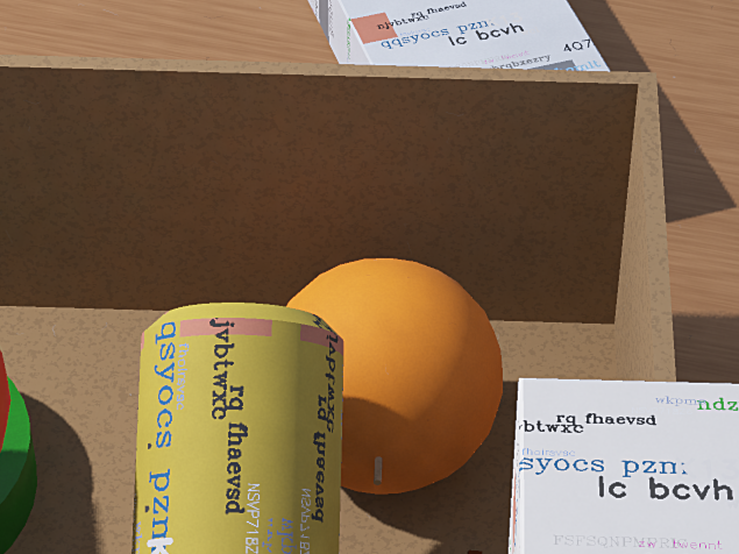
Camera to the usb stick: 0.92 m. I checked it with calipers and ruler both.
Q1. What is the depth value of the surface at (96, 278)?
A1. 0.874 m.

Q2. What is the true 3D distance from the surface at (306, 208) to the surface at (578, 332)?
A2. 0.115 m.

